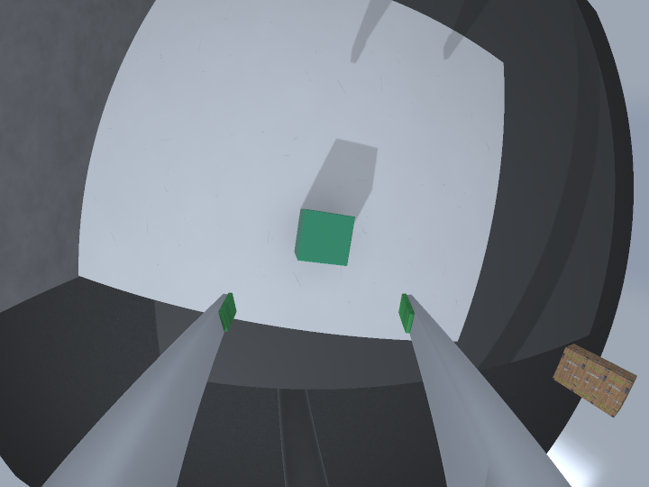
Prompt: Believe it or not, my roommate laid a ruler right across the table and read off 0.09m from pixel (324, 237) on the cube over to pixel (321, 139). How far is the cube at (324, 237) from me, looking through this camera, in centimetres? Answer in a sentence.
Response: The z-distance from the camera to the cube at (324, 237) is 19.1 centimeters.

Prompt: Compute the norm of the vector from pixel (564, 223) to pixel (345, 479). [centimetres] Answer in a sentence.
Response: Taking depth into account, pixel (564, 223) and pixel (345, 479) are 196.8 centimeters apart.

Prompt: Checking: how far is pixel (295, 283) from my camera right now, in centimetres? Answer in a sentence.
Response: The distance from the camera to pixel (295, 283) is 23 centimeters.

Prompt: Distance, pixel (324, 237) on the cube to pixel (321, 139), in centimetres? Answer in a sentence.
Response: Going straight from pixel (324, 237) on the cube to pixel (321, 139) covers 9 centimeters.

